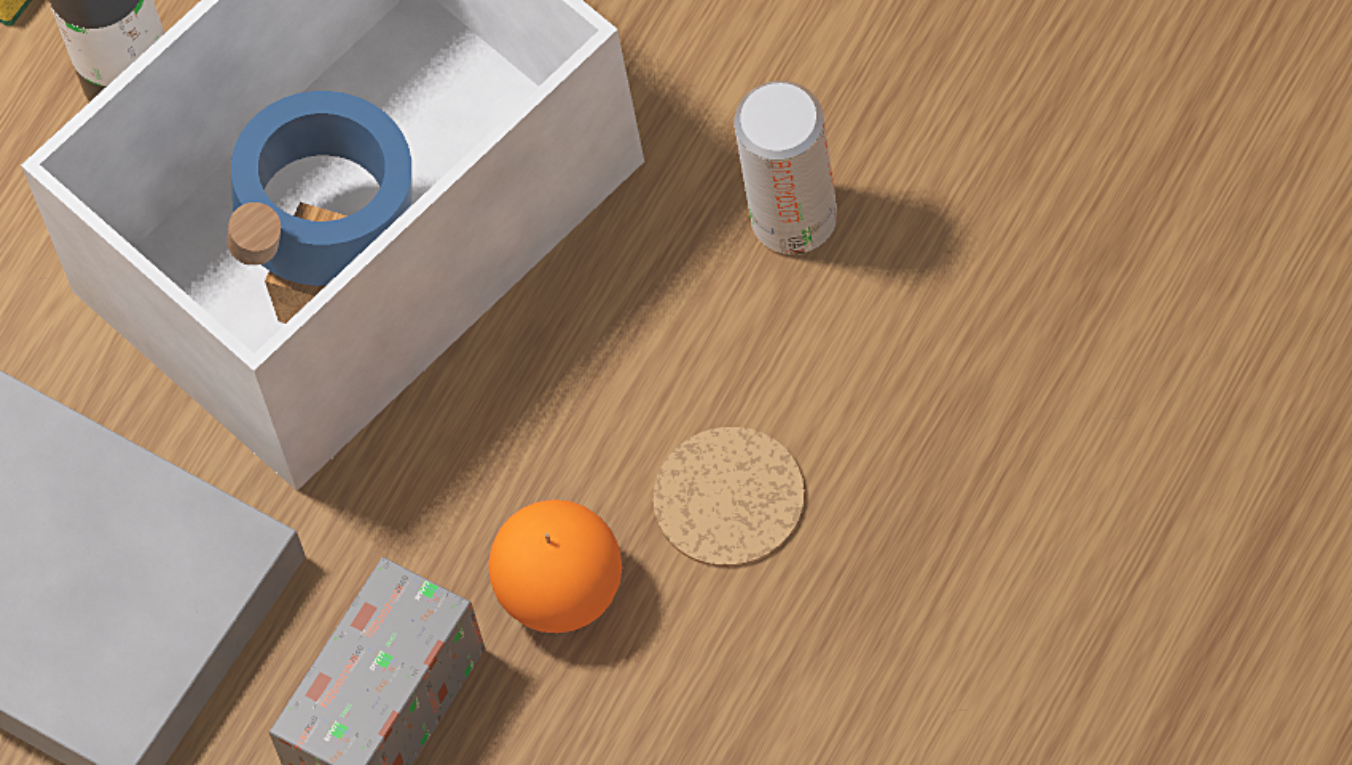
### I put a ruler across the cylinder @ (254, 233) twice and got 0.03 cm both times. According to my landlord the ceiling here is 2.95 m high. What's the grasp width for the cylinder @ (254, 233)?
About 0.03 m, going by the photo. Is 0.03 cm a typo?

